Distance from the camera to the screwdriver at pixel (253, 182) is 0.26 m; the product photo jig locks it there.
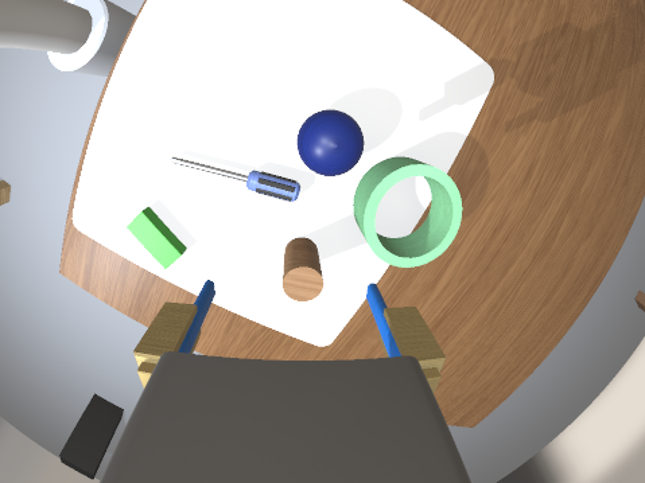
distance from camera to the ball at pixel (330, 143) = 0.218 m
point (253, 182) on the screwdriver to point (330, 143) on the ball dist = 0.082 m
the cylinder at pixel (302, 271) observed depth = 0.249 m
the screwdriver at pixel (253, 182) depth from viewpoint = 0.26 m
